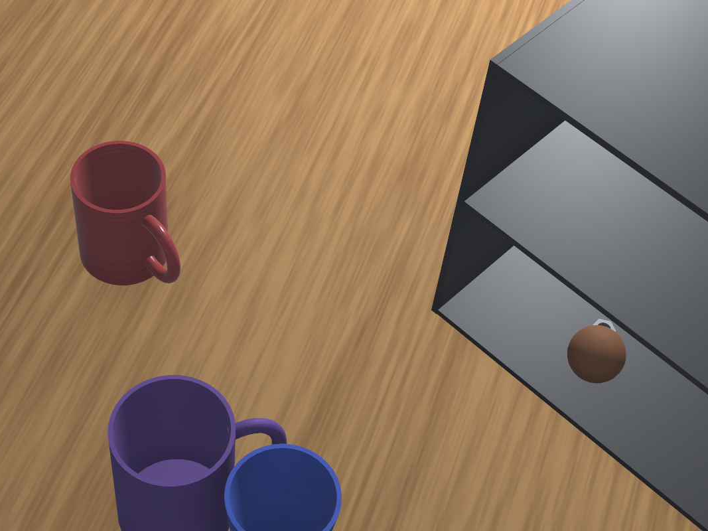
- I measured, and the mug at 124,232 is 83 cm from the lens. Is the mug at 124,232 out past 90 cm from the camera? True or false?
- false
